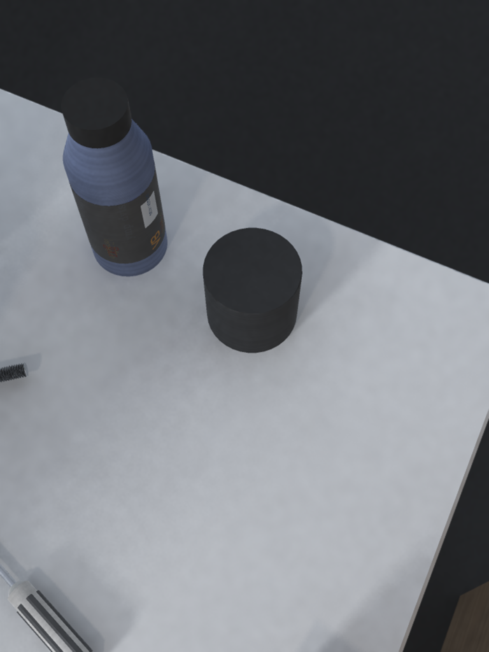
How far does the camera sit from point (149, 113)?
Approximately 1565 mm.
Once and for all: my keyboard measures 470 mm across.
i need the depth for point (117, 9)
Approximately 1683 mm.
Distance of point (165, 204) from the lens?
Approximately 481 mm.
